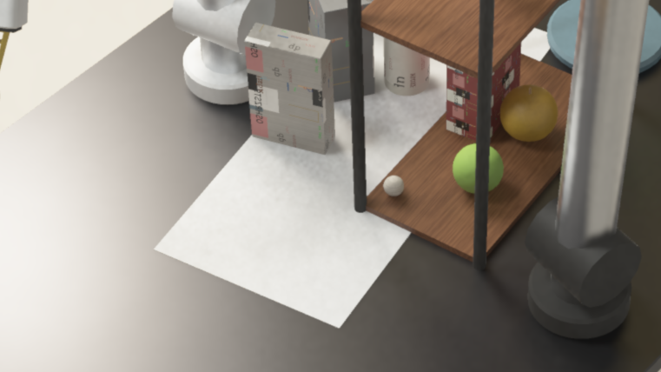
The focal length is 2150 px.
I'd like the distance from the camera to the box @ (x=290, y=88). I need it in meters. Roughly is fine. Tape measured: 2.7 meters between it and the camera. 2.7 meters
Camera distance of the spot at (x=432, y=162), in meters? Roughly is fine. ~2.7 meters
